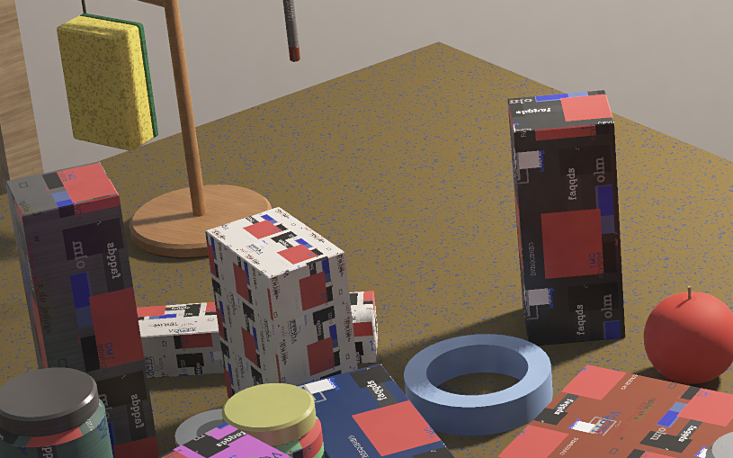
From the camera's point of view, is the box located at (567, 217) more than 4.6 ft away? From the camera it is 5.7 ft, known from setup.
Yes.
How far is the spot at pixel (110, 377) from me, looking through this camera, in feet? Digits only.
5.4
